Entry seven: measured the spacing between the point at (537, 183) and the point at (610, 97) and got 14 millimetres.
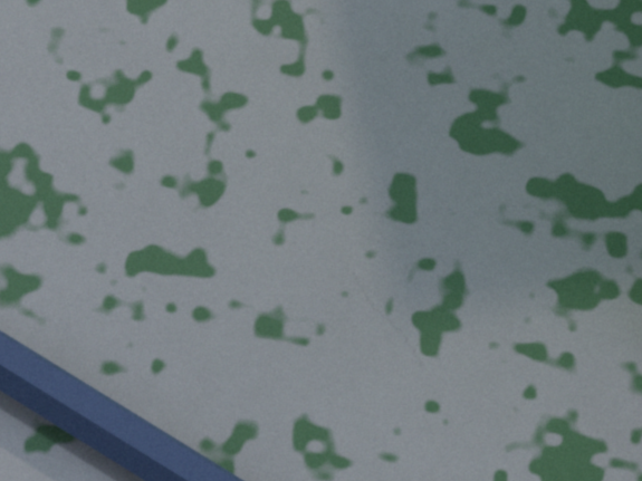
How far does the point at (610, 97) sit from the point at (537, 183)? 14 millimetres
